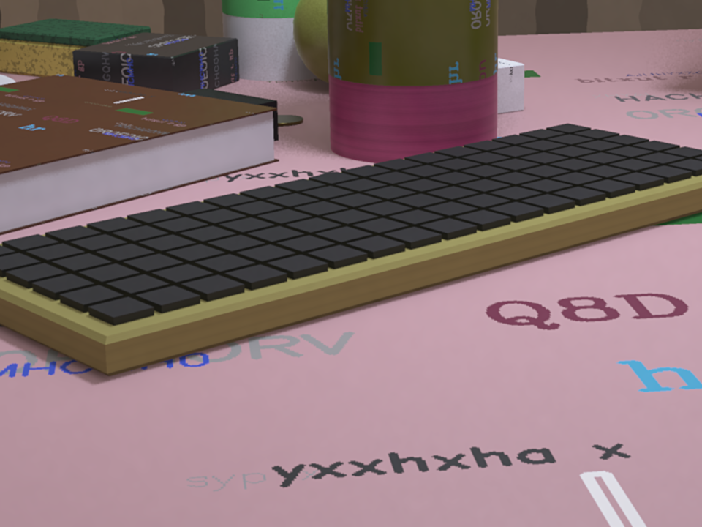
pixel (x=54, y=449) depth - 498 mm
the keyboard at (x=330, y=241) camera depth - 646 mm
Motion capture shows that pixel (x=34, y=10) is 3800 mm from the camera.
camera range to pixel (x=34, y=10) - 3800 mm
